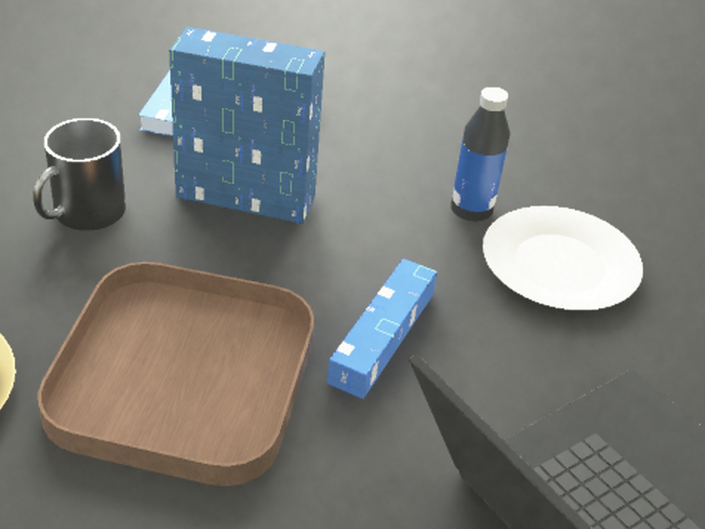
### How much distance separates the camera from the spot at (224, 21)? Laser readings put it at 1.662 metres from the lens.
1.662 metres

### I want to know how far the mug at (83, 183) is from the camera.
1.202 metres

